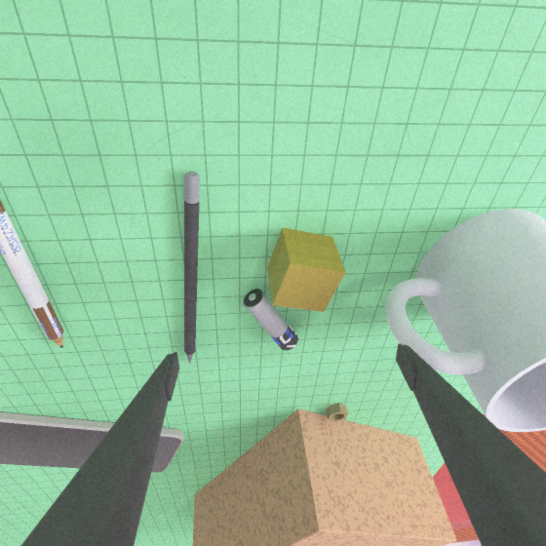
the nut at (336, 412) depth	33.4 centimetres.
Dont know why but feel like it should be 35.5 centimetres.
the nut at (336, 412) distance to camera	33.4 centimetres.
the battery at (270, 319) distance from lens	23.6 centimetres.
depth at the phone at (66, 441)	31.6 centimetres.
